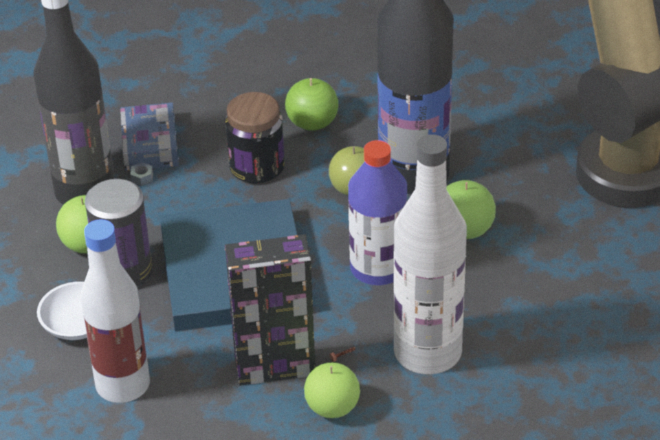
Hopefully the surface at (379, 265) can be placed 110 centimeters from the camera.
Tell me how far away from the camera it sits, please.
approx. 204 centimeters
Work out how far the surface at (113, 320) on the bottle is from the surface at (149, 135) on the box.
approx. 43 centimeters
